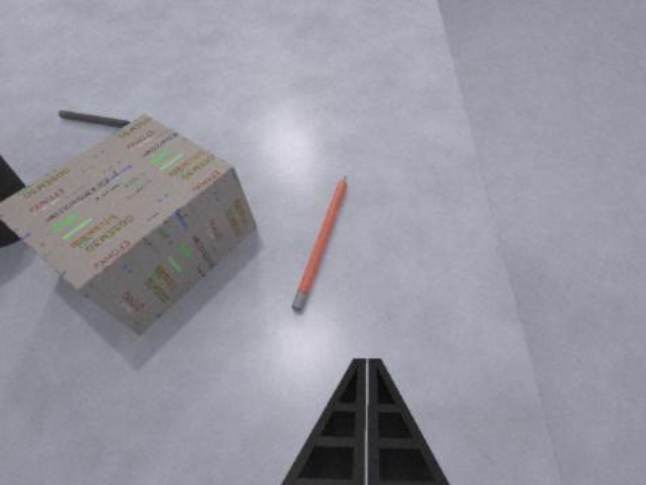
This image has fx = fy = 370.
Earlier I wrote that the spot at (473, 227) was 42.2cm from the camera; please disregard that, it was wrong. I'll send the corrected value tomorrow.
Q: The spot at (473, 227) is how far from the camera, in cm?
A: About 33.3cm
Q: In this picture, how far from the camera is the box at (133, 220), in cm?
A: About 26.6cm
